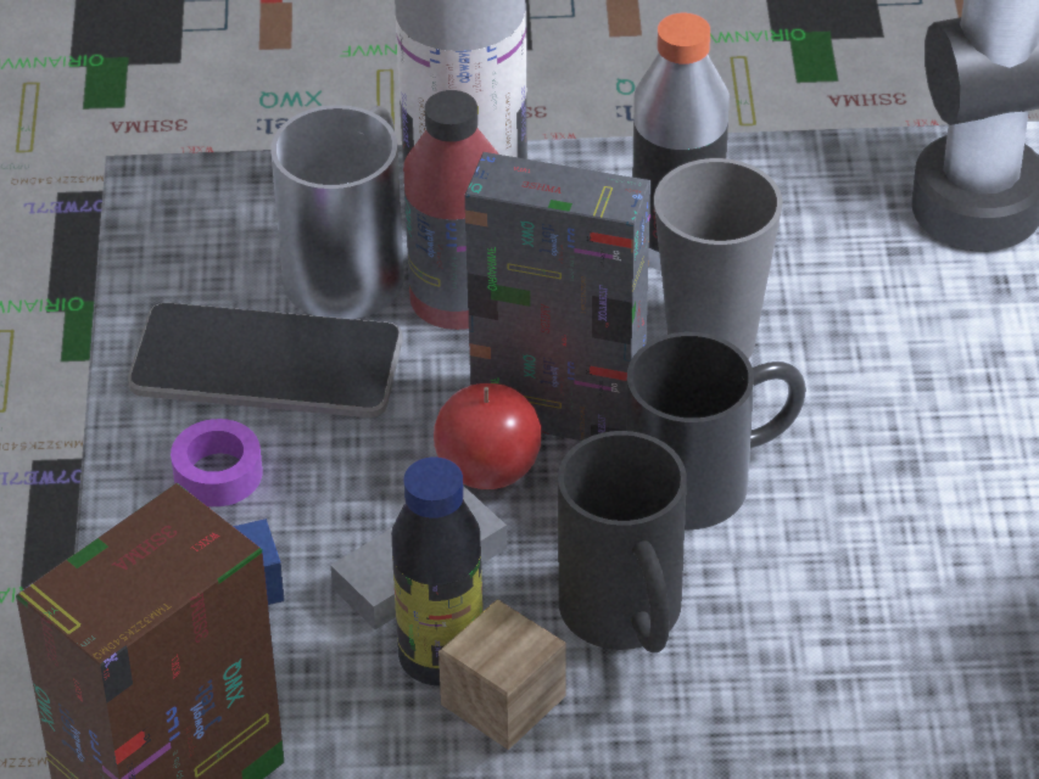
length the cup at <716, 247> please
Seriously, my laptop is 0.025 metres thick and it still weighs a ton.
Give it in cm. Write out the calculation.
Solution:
Depth ≈ 178.8 cm
Edge pixels: (692, 331), (726, 160)
Size in pixels = √((726 - 692)² + (331 - 160)²) = 174 px
Focal length ≈ 3130 px
Physical size = depth × size in pixels / focal length = 178.8 × 174 / 3130 = 9.9 cm
